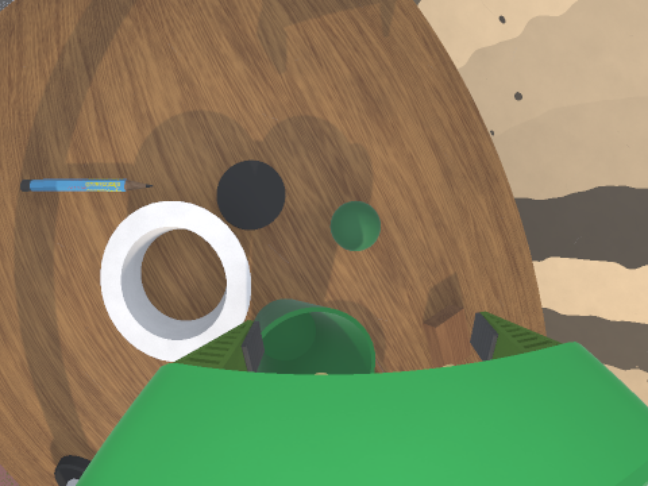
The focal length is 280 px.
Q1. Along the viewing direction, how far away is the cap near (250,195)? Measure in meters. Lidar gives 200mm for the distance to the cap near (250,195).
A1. 0.2

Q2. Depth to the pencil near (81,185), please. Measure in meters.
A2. 0.157

